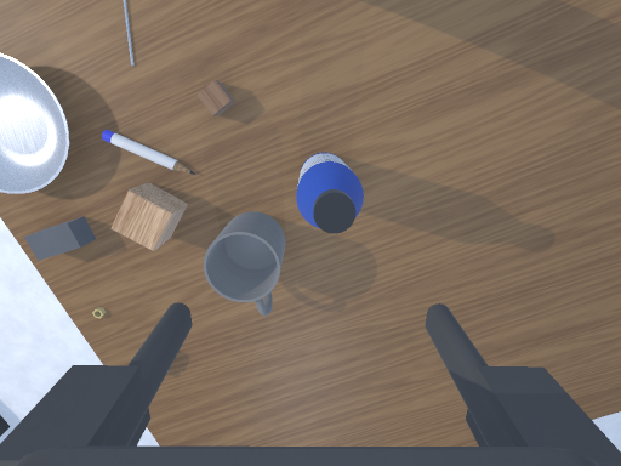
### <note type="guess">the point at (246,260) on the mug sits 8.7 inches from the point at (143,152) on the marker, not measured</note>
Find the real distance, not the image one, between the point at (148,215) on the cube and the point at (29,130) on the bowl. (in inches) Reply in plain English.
Straight-line distance, the point at (148,215) on the cube to the point at (29,130) on the bowl: 7 inches.

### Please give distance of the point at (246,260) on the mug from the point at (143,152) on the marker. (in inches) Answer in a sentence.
Going straight from the point at (246,260) on the mug to the point at (143,152) on the marker covers 6.9 inches.

